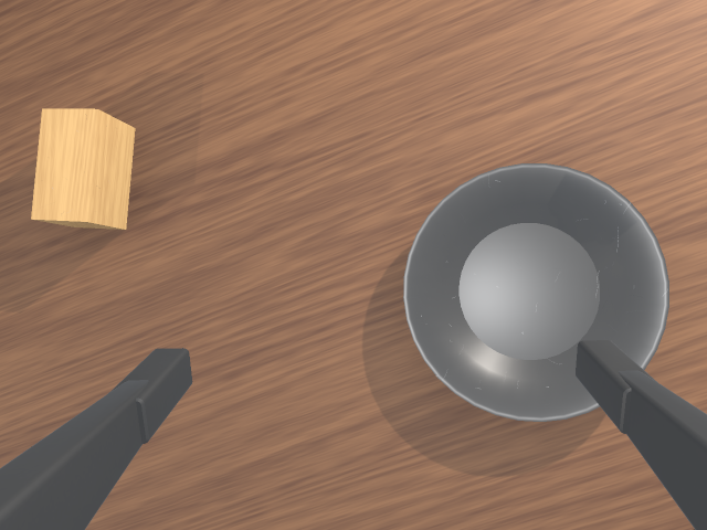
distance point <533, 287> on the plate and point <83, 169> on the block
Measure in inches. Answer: The distance from point <533, 287> on the plate to point <83, 169> on the block is 11.9 in.
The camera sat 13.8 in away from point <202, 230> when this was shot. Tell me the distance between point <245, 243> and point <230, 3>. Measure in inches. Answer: Straight-line distance, point <245, 243> to point <230, 3>: 6.4 in.
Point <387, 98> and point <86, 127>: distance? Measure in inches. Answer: From point <387, 98> to point <86, 127> it is 7.3 in.
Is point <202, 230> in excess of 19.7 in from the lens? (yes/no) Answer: no
